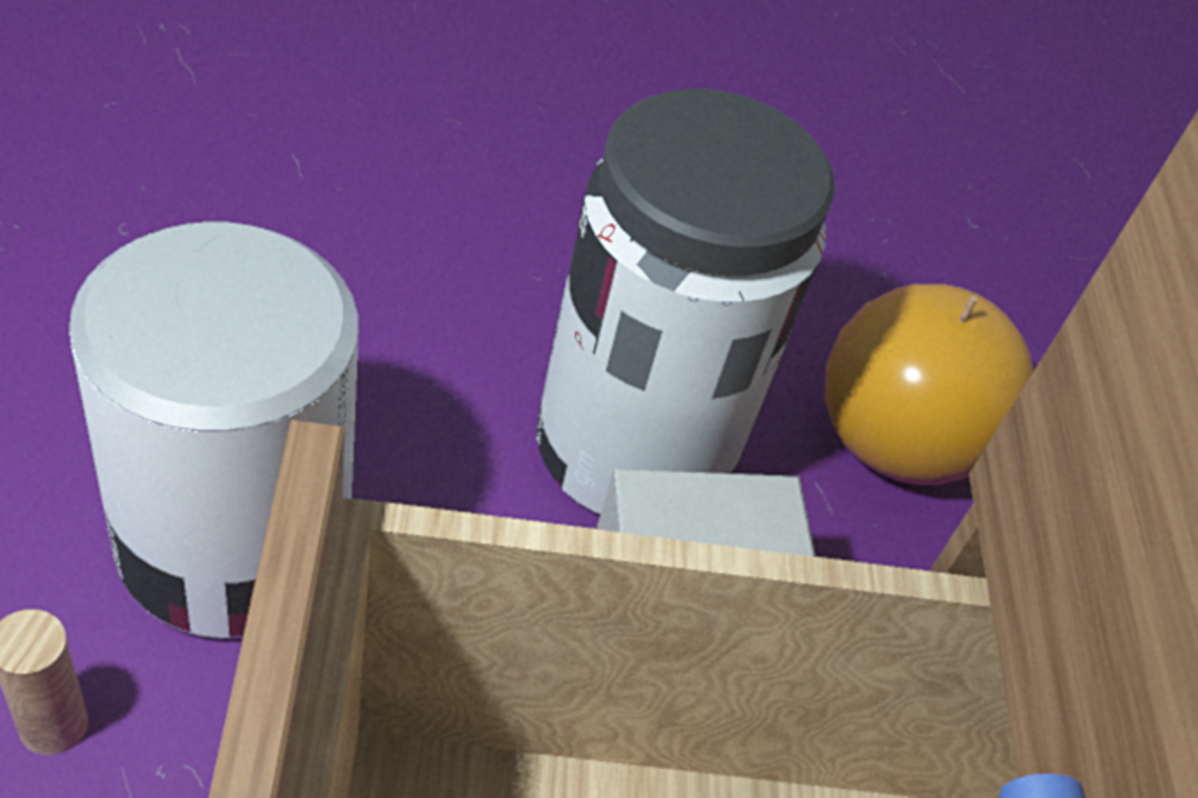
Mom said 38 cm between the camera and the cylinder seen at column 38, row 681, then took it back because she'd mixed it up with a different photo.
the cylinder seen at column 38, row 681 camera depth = 36.7 cm
